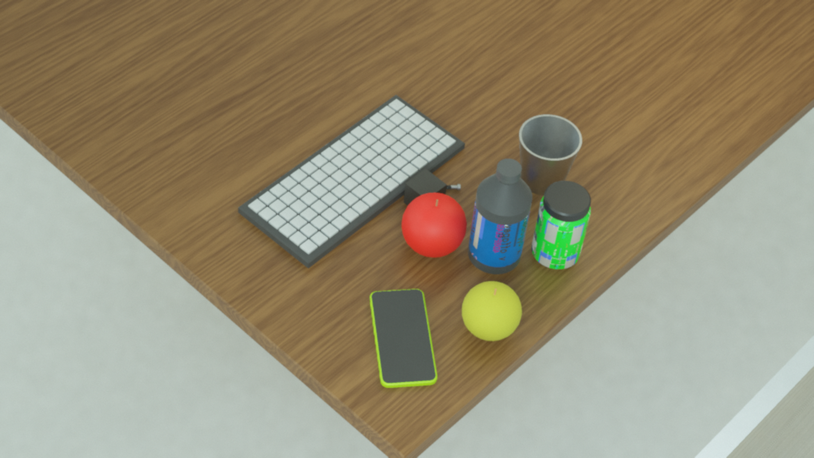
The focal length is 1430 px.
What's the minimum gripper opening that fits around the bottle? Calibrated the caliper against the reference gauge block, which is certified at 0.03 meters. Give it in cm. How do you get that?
Depth ≈ 177.0 cm
Endpoints: (474, 211), (527, 220)
Apparent size = √((527 - 474)² + (220 - 211)²) = 54 px
Real size = depth · apparent size / focal length = 177.0 · 54 / 1430 = 6.7 cm
